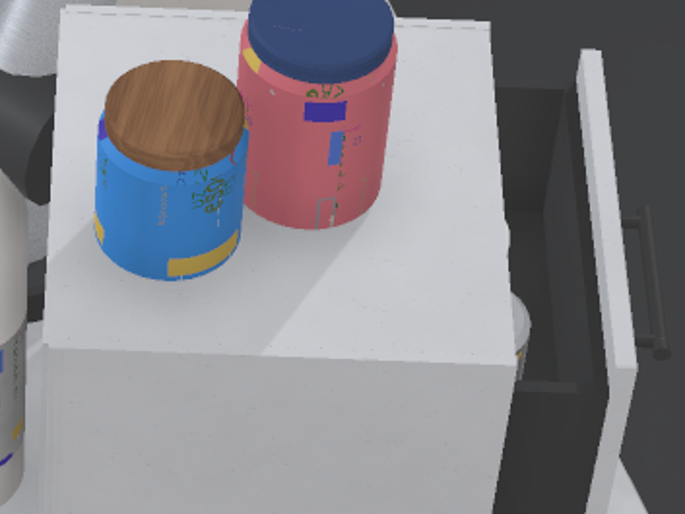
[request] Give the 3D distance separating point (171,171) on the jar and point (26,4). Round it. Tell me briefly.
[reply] The vector from point (171,171) on the jar to point (26,4) has a length of 0.4 m.
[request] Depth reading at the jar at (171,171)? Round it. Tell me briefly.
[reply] The jar at (171,171) has a depth from the camera of 1.8 m.
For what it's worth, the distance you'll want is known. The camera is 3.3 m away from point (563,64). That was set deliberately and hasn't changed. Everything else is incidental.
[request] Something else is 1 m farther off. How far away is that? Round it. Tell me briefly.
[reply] That would be 4.3 m.
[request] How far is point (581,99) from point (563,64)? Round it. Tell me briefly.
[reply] The segment joining point (581,99) and point (563,64) has a length of 1.3 m.
